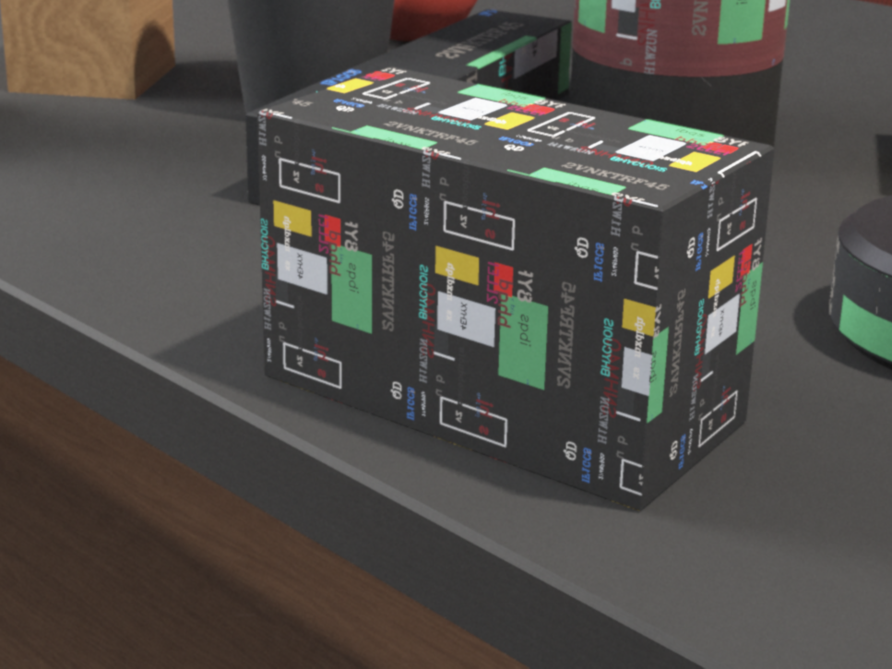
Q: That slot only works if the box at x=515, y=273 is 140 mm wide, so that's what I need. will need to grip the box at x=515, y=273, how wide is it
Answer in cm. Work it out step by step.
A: Depth ≈ 42.9 cm
Opposite edges: (261, 235), (753, 338)
Size in the image = √((753 - 261)² + (338 - 235)²) = 503 px
Focal length ≈ 1560 px
True size = depth · size in the image / focal length = 42.9 · 503 / 1560 = 13.8 cm
